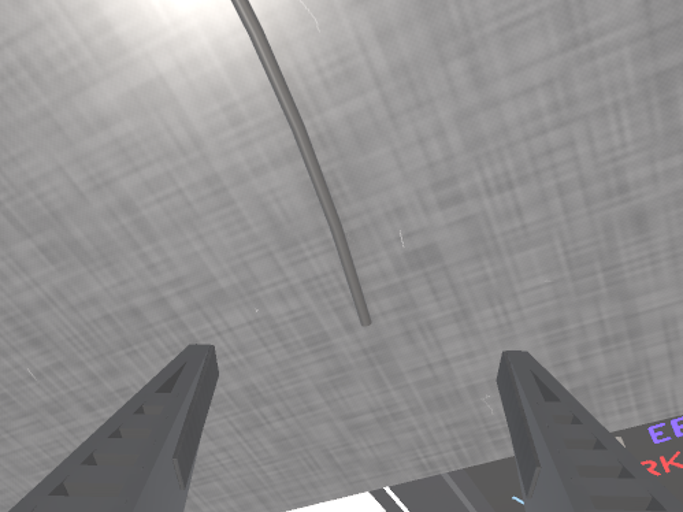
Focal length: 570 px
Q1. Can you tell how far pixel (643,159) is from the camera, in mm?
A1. 183 millimeters

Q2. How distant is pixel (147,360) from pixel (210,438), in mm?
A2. 53 millimeters

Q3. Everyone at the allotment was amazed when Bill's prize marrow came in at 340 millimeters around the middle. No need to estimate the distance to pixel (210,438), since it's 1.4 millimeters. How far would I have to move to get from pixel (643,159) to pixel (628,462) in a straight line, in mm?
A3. 140 millimeters

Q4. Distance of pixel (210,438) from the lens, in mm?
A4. I think there's been a mix-up: it looks like 267 millimeters, not 1.4 millimeters.

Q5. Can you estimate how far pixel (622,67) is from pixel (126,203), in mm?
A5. 166 millimeters

